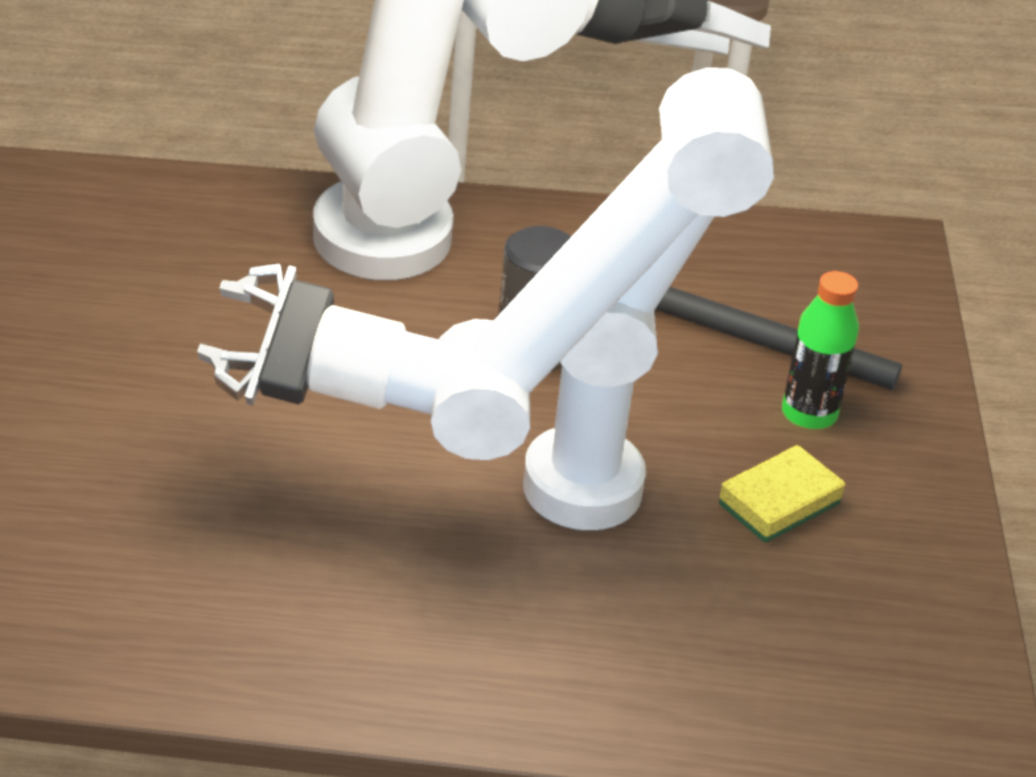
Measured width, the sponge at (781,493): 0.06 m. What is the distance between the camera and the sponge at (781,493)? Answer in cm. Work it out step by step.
Real span = 6.0 cm (as stated)
Edge pixels: (765, 461), (798, 525)
Span in the image = √((798 - 765)² + (525 - 461)²) = 72 px
Focal length ≈ 2080 px
Distance = focal length × real span / span in the image = 2080 × 6.0 / 72 = 173.3 cm
